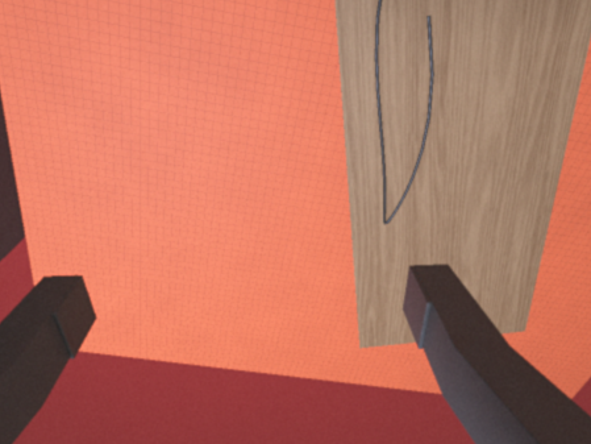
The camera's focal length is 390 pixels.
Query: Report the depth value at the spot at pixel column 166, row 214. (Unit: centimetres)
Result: 41.5 cm
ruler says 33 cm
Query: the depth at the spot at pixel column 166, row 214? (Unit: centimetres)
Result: 33 cm
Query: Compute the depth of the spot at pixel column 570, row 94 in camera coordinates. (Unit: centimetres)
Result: 28.9 cm
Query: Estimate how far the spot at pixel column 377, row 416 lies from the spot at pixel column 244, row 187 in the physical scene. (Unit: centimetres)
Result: 172.6 cm
